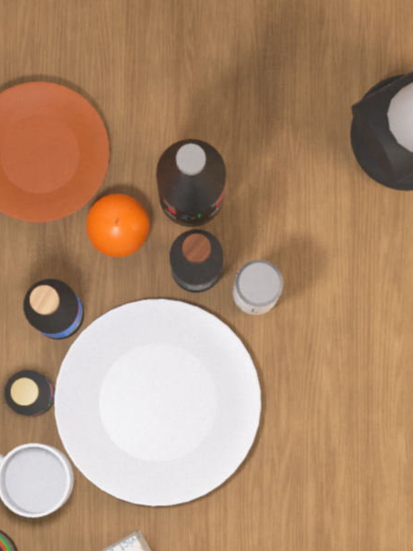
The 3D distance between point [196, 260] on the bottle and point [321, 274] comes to 0.27 metres.
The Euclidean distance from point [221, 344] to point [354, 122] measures 0.3 metres.
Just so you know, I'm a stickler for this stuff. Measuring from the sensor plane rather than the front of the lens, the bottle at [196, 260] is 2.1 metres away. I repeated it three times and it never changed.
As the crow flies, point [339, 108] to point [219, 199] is 0.23 metres.
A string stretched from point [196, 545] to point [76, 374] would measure 0.24 metres.
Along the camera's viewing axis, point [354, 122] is 2.31 metres out.
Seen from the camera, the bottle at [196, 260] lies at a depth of 2.1 metres.
